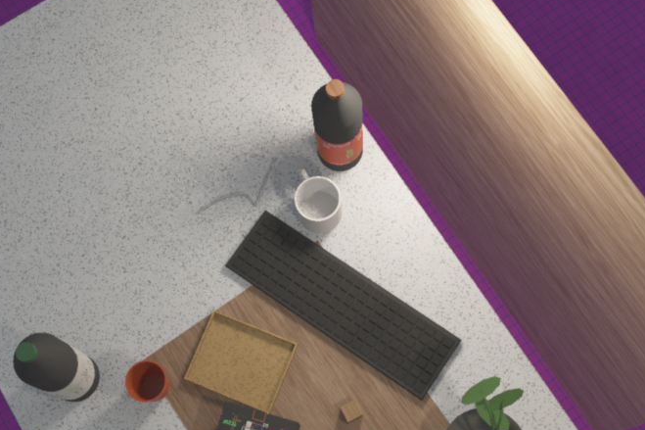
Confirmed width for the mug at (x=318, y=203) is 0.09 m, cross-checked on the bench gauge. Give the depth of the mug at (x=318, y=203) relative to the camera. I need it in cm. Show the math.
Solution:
True size = 9.0 cm (given)
Edge pixels: (295, 200), (341, 200)
Apparent size = 341 - 295 = 46 px
Focal length ≈ 1100 px
Depth = focal length · true size / apparent size = 1100 · 9.0 / 46 = 215.2 cm
